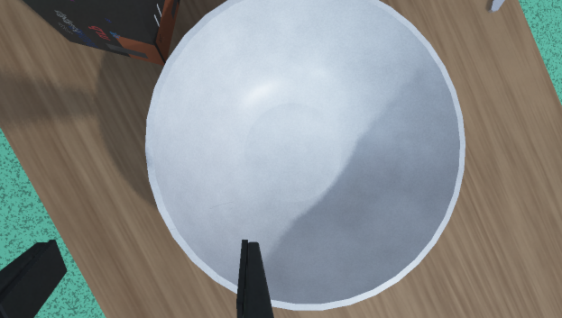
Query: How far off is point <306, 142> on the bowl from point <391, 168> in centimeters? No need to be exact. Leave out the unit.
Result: 5
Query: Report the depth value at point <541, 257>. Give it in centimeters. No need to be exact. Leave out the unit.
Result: 24
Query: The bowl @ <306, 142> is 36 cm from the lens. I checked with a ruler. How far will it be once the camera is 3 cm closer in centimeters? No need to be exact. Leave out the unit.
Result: 33
